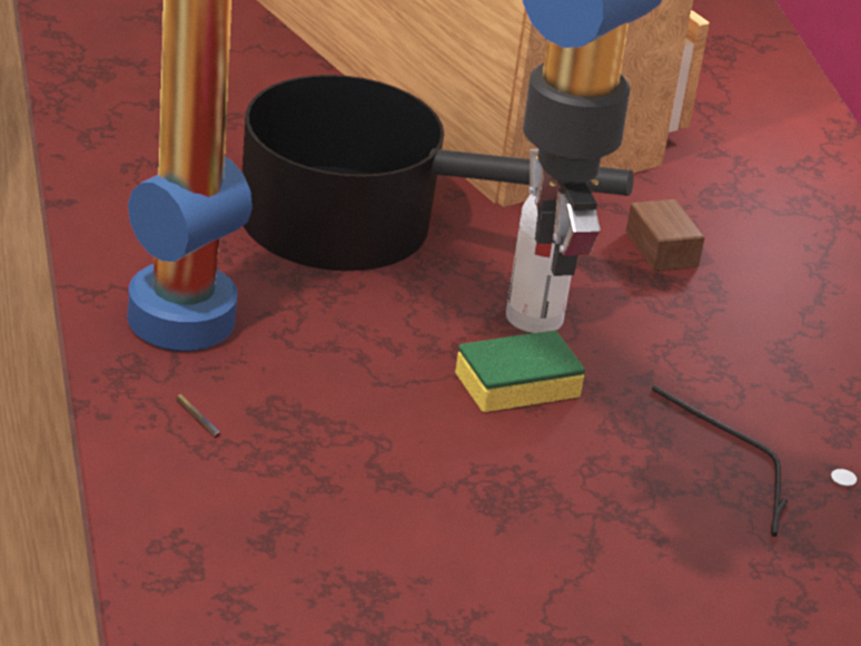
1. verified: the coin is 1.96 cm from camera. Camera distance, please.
I think there's been a mix-up: it looks like 1.96 m, not 1.96 cm.
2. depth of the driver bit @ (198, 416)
1.94 m.
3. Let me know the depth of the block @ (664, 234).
2.19 m.
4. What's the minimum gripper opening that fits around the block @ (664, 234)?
0.06 m.
